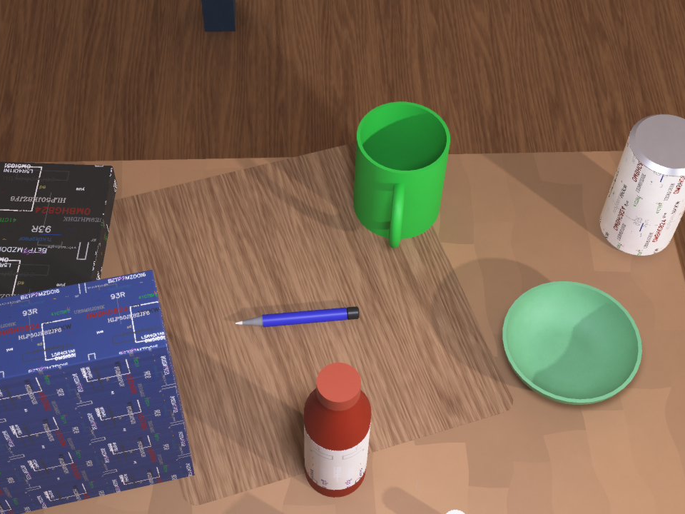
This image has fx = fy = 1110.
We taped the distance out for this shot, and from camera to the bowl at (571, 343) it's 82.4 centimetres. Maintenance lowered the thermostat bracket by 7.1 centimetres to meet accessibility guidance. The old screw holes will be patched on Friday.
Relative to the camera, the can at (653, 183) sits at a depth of 79.8 centimetres.
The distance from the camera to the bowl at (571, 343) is 82.4 centimetres.
